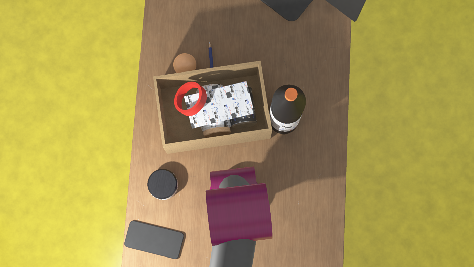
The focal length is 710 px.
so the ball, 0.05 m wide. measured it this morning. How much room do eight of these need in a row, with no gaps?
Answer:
It works out to 0.4 m.
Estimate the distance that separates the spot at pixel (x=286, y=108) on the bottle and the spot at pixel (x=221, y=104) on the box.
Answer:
Straight line: 0.18 m.
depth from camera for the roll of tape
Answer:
It's 1.55 m away.
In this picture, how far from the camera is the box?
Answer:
The depth is 1.53 m.
